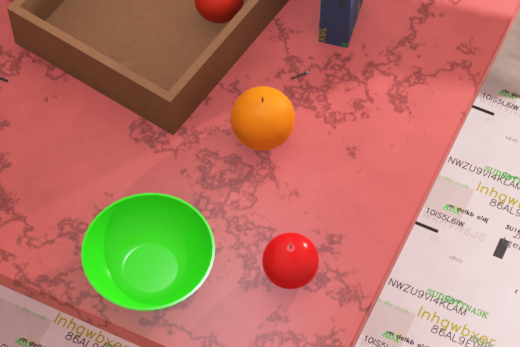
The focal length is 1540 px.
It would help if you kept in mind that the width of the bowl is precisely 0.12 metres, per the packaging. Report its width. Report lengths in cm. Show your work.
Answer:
True size ≈ 12.0 cm, as given
No estimate is needed, so the answer is 12.0 cm.
